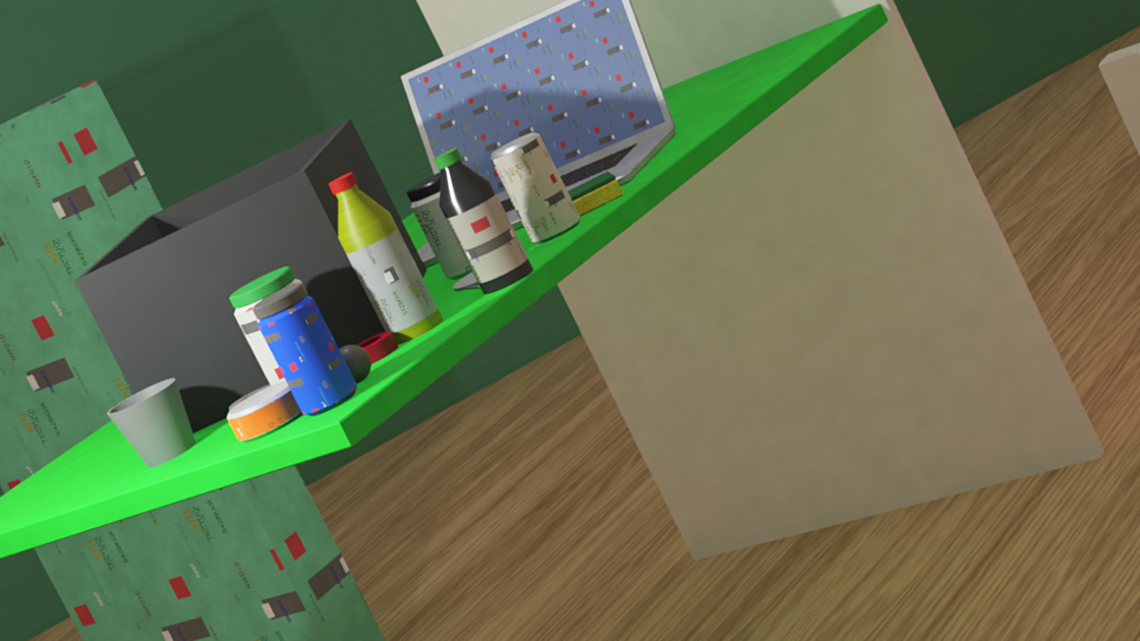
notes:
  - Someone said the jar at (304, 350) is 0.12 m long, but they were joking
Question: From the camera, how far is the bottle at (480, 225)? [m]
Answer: I'd estimate 2.97 m.

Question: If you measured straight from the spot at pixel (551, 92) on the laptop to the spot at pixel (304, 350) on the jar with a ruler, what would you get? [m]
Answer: Just about 0.93 m.

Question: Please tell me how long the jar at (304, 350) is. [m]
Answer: Around 0.14 m long.

